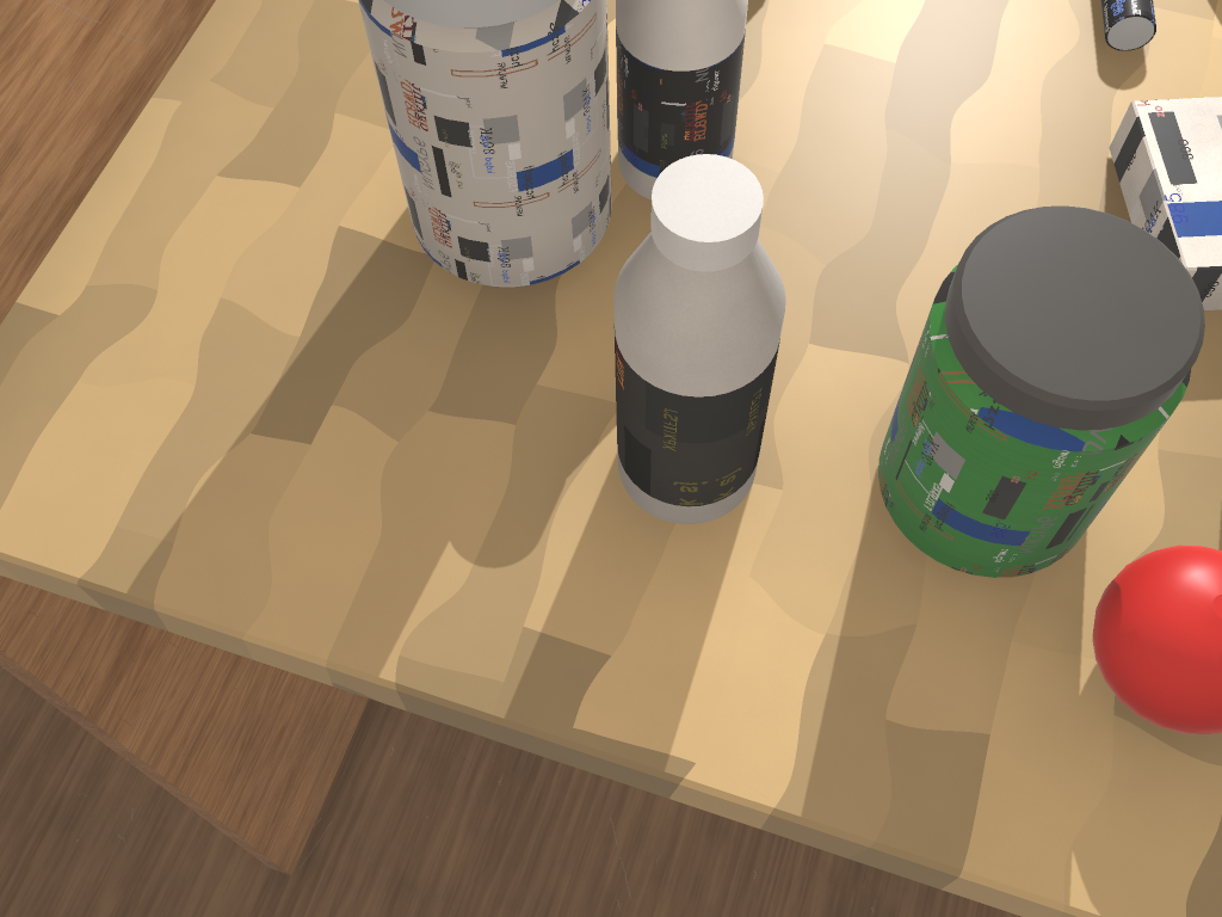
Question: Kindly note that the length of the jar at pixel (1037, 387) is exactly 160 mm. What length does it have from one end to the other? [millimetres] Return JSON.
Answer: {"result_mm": 160}

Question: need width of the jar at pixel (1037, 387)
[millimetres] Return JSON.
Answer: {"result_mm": 91}

